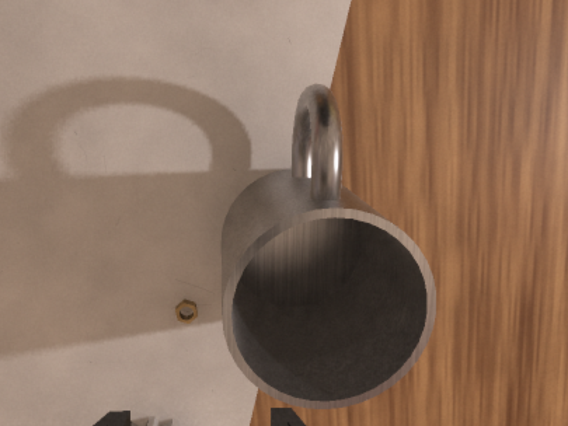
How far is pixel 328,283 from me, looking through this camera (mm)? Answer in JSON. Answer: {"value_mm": 252}
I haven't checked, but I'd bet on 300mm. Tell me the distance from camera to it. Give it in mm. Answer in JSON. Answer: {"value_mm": 252}
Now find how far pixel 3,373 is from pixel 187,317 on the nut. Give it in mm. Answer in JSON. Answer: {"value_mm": 94}
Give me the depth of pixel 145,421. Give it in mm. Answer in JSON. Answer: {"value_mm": 261}
